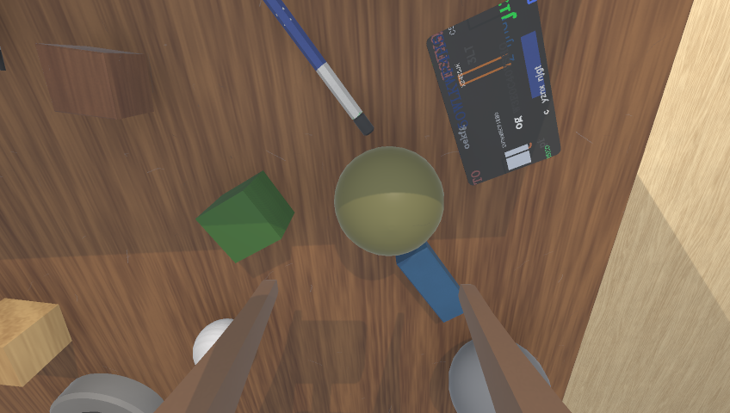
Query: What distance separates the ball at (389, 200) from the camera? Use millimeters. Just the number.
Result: 133
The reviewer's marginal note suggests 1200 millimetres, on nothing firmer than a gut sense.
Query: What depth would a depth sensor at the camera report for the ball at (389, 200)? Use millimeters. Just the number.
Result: 133
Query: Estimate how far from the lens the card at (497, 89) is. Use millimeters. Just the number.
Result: 163
